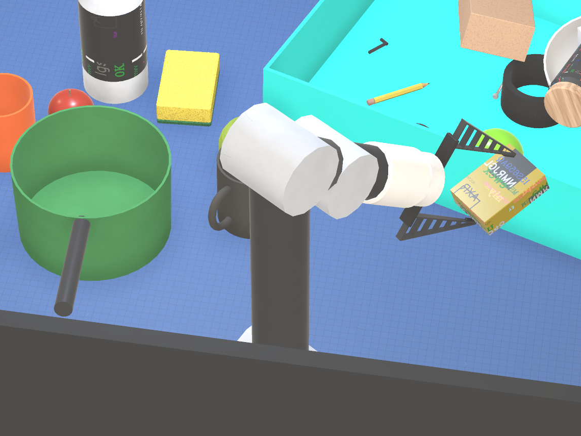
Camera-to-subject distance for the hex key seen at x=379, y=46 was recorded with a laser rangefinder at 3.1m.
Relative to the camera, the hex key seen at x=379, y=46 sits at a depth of 3.1m.
